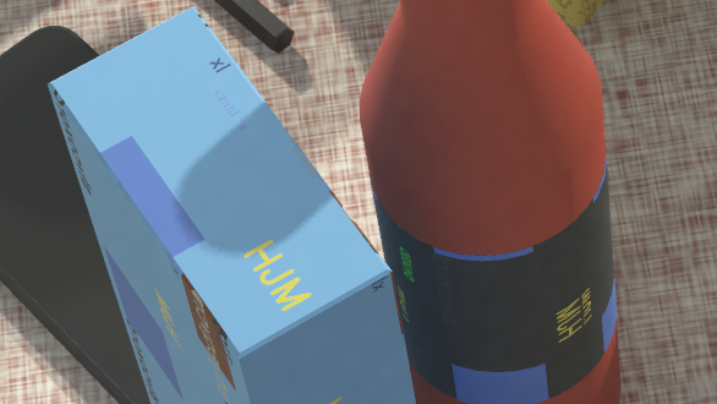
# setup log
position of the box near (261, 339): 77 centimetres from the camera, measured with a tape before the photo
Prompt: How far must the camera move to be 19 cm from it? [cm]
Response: 58 cm

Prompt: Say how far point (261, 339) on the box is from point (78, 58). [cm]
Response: 33.3 cm

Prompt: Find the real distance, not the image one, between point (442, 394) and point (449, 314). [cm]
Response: 5.5 cm

